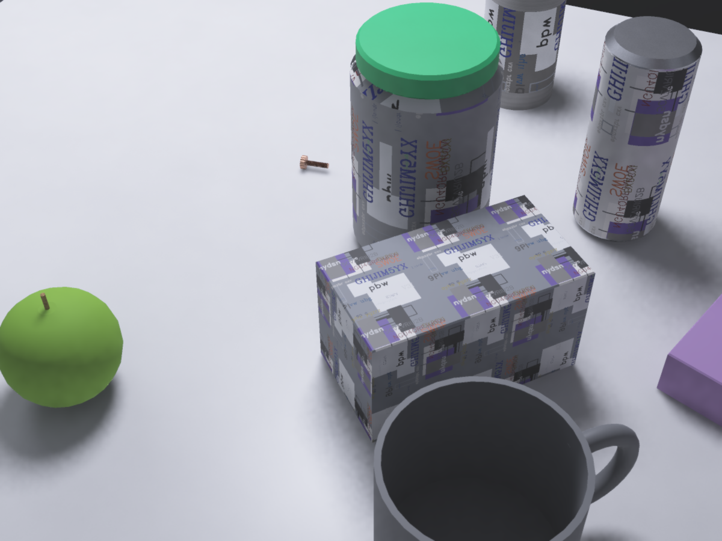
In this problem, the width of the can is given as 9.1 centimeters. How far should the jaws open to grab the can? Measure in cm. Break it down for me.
Real size = 9.1 cm (given)
No estimate is needed, so the answer is 9.1 cm.
